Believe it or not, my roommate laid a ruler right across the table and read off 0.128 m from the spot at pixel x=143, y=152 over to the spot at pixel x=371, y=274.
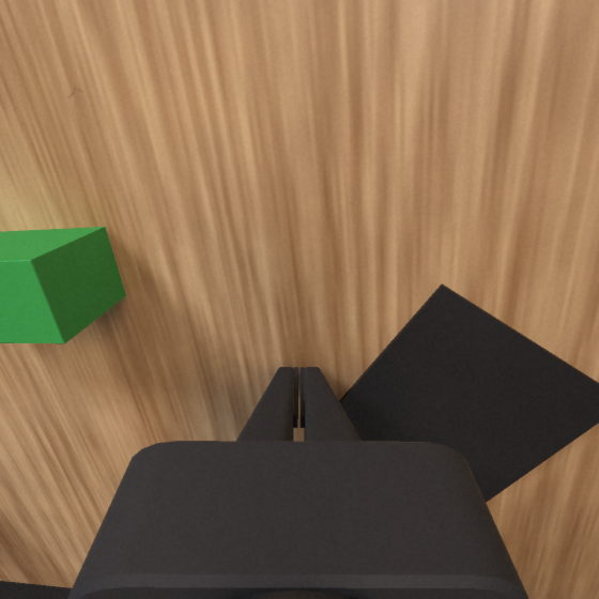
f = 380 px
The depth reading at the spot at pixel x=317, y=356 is 0.224 m.
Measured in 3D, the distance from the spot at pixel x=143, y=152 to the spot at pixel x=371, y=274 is 0.128 m.
